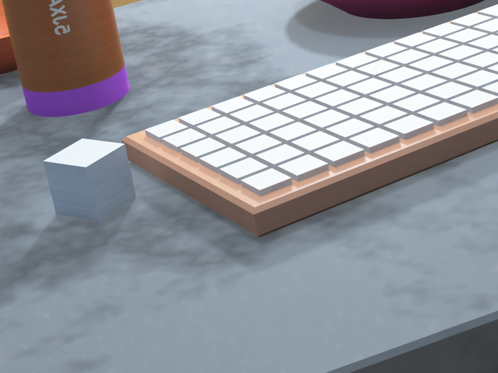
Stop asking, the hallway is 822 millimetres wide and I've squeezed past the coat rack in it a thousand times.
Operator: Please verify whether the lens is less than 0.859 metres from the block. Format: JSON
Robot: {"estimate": true}
